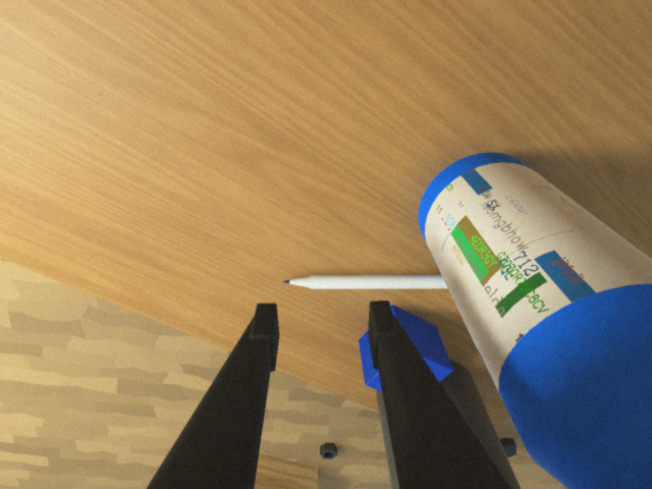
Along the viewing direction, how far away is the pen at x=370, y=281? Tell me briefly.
It's 223 mm away.
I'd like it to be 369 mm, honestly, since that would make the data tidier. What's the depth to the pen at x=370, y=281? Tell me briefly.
223 mm from the camera.
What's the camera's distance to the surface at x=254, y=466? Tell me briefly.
Its depth is about 92 mm.
